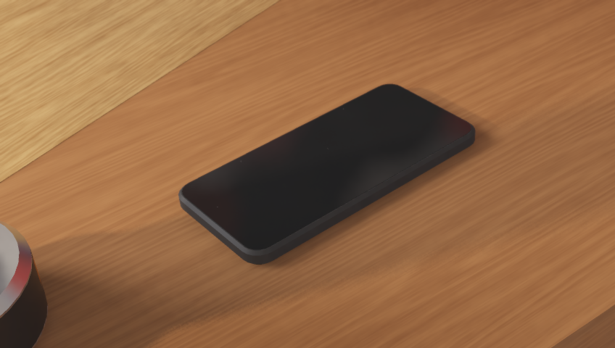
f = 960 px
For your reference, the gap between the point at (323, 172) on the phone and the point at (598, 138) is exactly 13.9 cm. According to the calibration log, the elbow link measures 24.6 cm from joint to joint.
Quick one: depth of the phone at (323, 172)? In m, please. 0.459 meters
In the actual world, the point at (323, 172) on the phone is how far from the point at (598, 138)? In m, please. 0.139 meters
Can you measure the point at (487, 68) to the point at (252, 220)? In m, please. 0.183 meters
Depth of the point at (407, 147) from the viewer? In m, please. 0.47 meters
